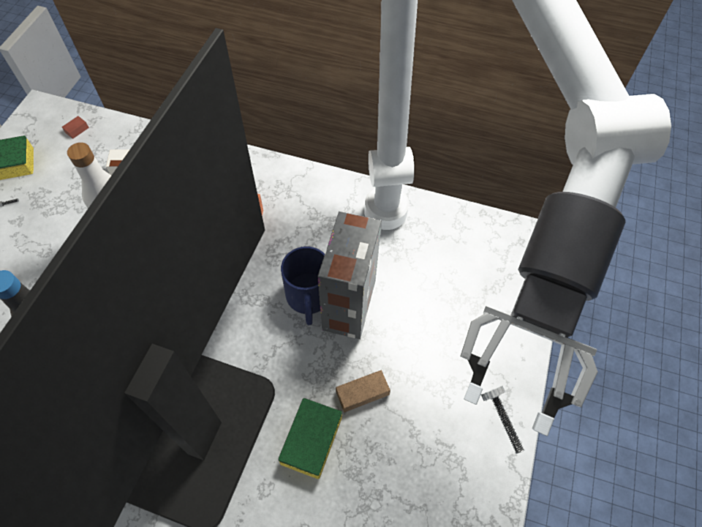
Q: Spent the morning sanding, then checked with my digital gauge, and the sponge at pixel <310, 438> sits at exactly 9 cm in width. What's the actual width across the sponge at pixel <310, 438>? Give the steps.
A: True size = 9.0 cm, as given
So the width is 9.0 cm.
